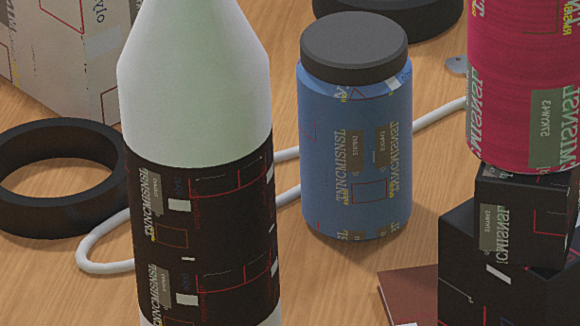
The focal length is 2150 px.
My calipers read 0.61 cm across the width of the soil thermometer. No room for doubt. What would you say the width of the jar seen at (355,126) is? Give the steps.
Distance ≈ 123.0 cm
Opposite edges: (298, 126), (412, 126)
Size in the image = 412 - 298 = 114 px
Actual size = distance × size in the image / focal length = 123.0 × 114 / 2150 = 6.5 cm
